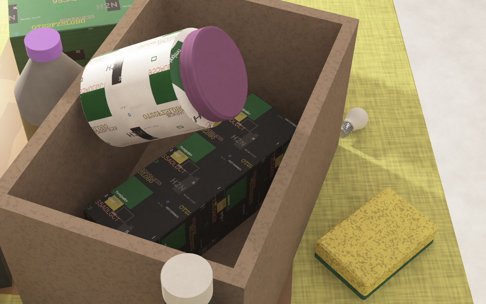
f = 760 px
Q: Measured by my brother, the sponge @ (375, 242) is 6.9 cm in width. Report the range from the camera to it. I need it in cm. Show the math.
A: Real span = 6.9 cm (your figure)
Endpoints: (352, 213), (400, 270)
Apparent span = √((400 - 352)² + (270 - 213)²) = 75 px
Distance = focal length · real span / apparent span = 760 · 6.9 / 75 = 69.9 cm
